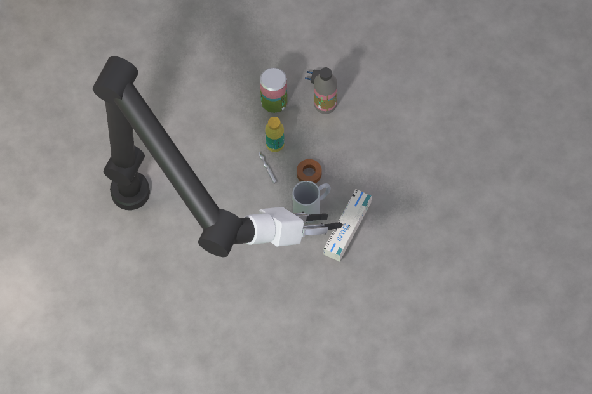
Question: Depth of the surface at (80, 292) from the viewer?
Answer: 4.29 m.

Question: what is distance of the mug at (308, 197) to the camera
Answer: 4.37 m.

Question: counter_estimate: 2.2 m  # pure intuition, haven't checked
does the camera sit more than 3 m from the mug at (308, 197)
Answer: Yes.

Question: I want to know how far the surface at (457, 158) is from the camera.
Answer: 4.43 m.

